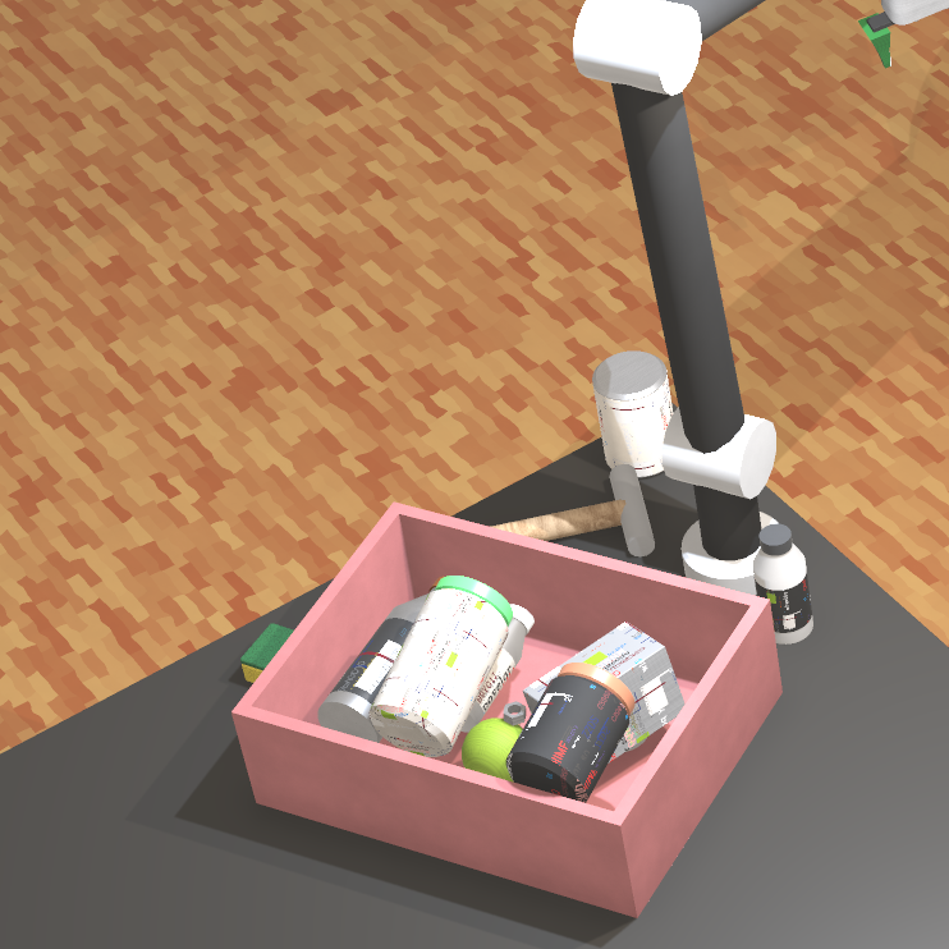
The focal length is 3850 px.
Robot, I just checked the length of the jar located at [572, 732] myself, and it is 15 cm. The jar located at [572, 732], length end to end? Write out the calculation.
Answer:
Physical span = 15.0 cm (as stated)
So the length is 15.0 cm.
